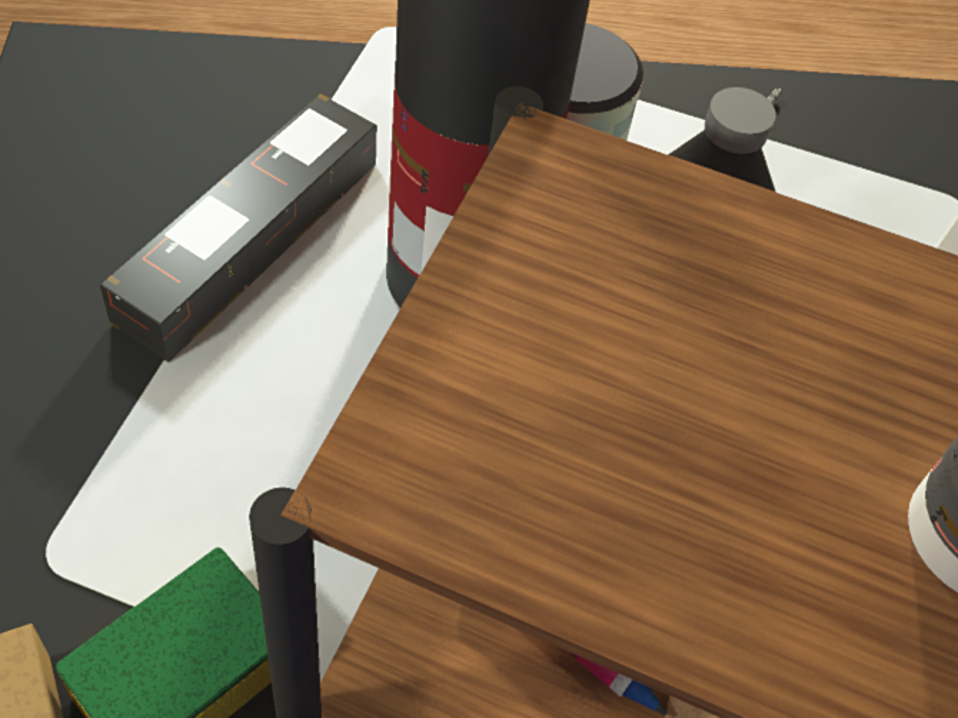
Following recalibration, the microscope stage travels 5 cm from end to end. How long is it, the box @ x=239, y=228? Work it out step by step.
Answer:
Distance from the camera ≈ 70.7 cm
Edges: (124, 333), (355, 113)
Size in pixels = √((355 − 124)² + (333 − 113)²) = 319 px
Focal length ≈ 1210 px
Physical size = distance from the camera × size in pixels / focal length = 70.7 × 319 / 1210 = 18.6 cm
